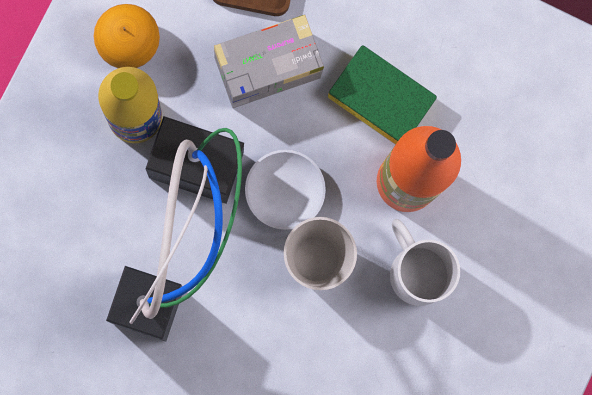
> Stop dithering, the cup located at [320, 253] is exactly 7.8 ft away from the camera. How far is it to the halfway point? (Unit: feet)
3.9
